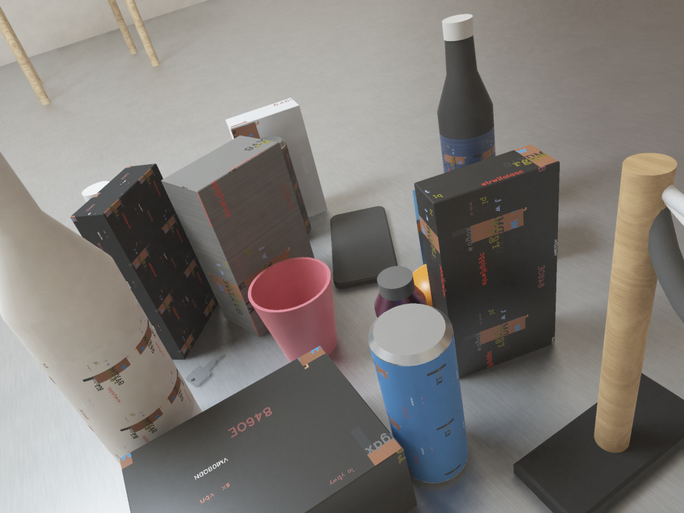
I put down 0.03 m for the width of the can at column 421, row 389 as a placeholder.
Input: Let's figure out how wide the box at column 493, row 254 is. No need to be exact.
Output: 0.1 m
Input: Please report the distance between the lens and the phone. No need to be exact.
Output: 0.63 m
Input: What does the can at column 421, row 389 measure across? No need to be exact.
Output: 0.05 m
